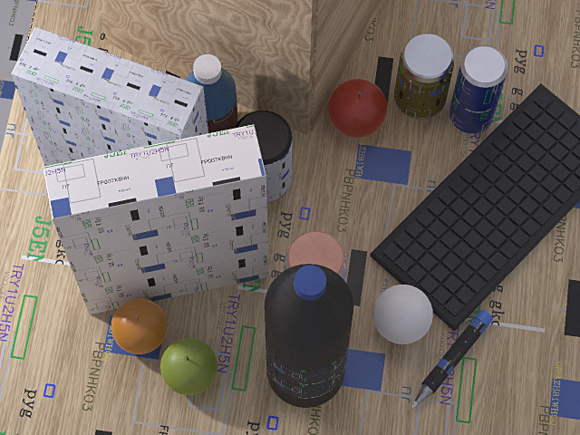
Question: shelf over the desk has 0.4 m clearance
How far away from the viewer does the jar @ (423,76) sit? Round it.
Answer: around 1.7 m

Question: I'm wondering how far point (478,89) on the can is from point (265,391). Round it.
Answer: around 0.4 m

